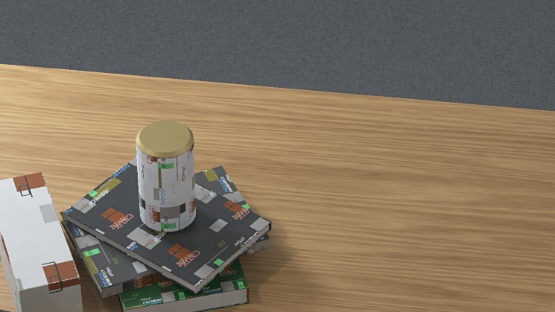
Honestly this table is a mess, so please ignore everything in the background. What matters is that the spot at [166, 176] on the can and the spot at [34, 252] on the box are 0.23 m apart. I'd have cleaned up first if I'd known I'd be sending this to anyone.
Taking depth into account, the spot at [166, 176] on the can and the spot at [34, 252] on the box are 0.23 m apart.
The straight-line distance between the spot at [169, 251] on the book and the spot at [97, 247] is 0.12 m.
